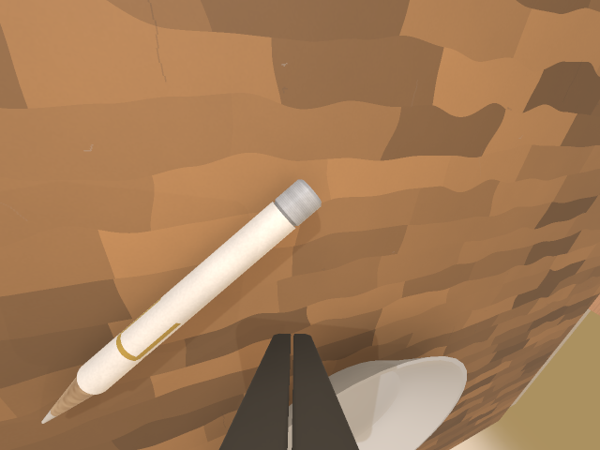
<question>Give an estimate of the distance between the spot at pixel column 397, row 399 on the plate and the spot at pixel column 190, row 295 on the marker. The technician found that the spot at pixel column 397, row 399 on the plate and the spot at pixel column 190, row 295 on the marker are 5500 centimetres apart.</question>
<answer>Roughly 19.2 centimetres. The 5500 centimetres figure must have the wrong number or unit.</answer>
